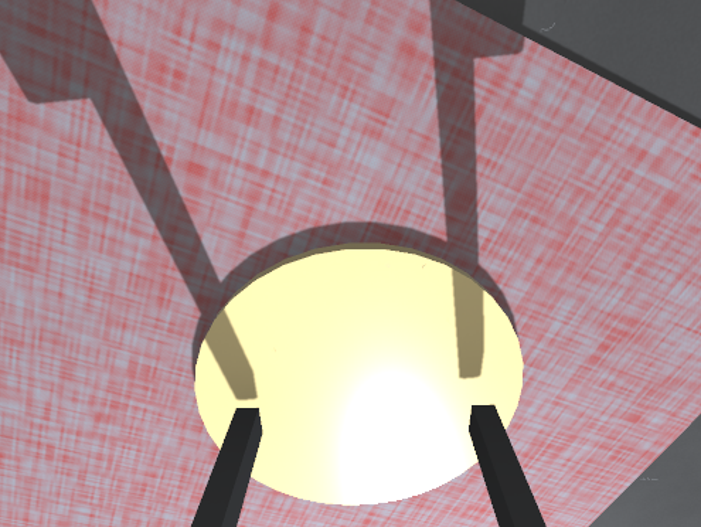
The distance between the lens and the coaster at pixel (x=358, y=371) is 0.115 m.
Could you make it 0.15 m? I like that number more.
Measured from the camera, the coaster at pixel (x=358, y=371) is 0.115 m away.
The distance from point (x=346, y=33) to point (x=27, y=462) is 0.164 m.
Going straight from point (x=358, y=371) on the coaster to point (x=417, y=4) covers 0.093 m.
